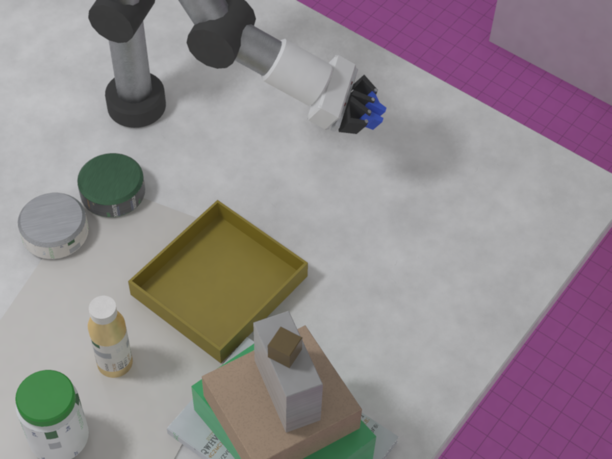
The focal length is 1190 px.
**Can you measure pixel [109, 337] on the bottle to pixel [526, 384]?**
131.7cm

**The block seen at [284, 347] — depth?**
117.5cm

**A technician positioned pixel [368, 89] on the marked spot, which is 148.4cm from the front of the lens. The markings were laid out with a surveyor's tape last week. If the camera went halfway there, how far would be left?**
74.2cm

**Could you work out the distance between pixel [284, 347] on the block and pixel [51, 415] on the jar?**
27.5cm

